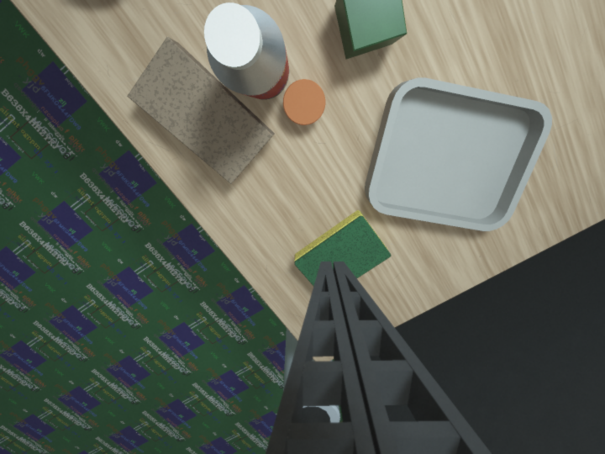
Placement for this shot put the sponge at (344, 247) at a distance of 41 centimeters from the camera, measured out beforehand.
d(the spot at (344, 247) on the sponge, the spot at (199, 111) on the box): 24 centimeters
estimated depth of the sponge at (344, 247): 41 centimeters
